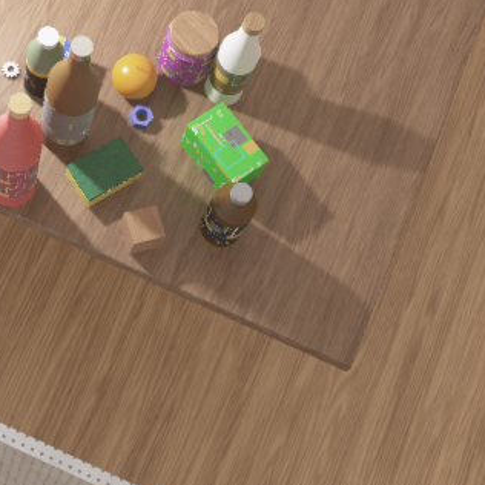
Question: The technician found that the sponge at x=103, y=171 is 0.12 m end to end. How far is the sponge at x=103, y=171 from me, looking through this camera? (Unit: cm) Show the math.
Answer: Actual span = 12.0 cm (your figure)
Endpoints: (73, 188), (132, 155)
Span in the image = √((132 − 73)² + (188 − 155)²) = 68 px
Focal length ≈ 1320 px
Depth = focal length × actual span ÷ span in the image = 1320 × 12.0 ÷ 68 = 232.9 cm
